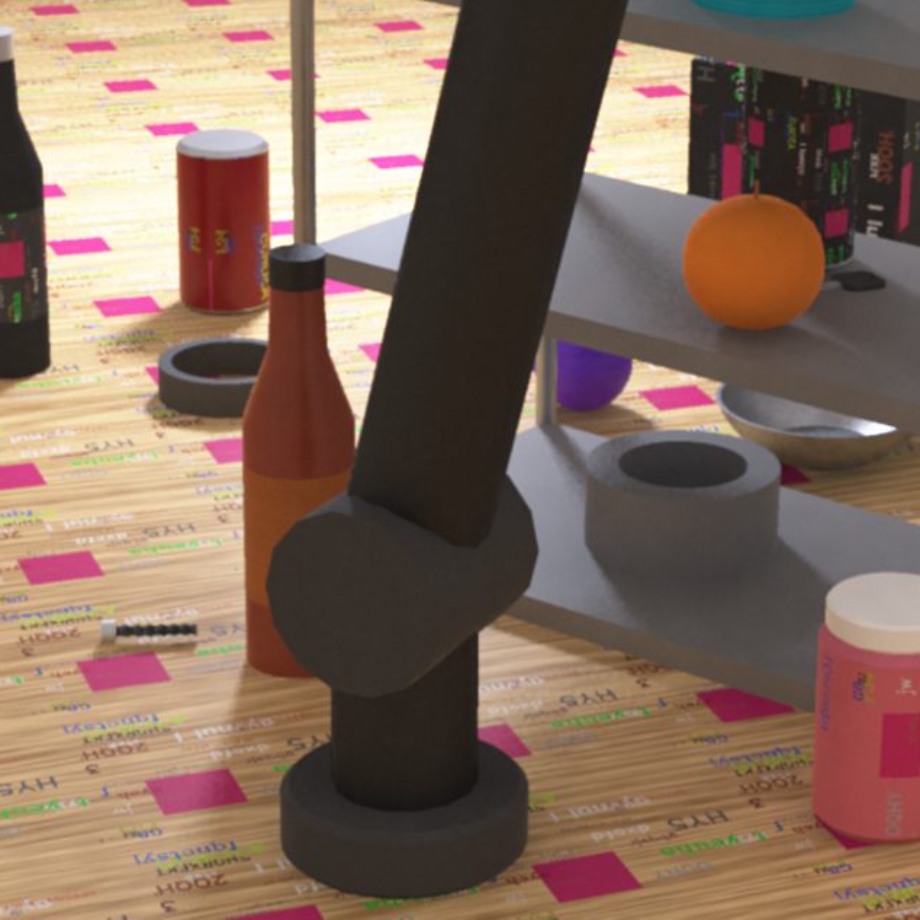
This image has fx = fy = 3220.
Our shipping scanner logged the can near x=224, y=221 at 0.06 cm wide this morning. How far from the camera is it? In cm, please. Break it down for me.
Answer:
0.06 cm can't be right, so I'll go by the picture.
Physical size ~ 6.5 cm
Edges: (177, 222), (270, 222)
Size in pixels = 270 - 177 = 93 px
Depth = focal length * physical size / size in pixels = 3220 * 6.5 / 93 = 225.1 cm
